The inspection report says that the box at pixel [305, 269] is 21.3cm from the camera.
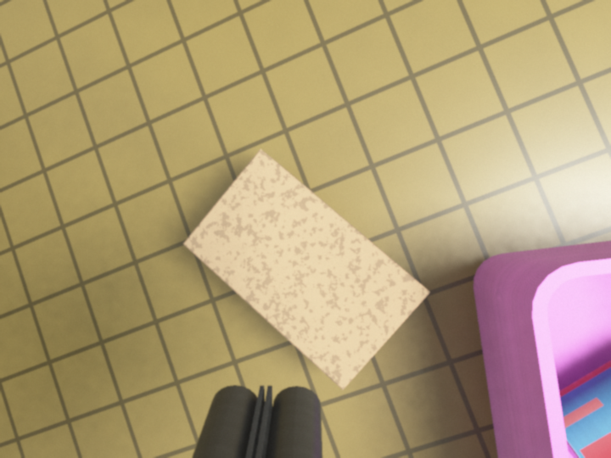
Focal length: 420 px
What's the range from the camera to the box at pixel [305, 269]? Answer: The depth is 21.3cm.
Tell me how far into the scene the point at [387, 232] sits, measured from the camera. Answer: The camera is 25.3cm from the point at [387, 232].
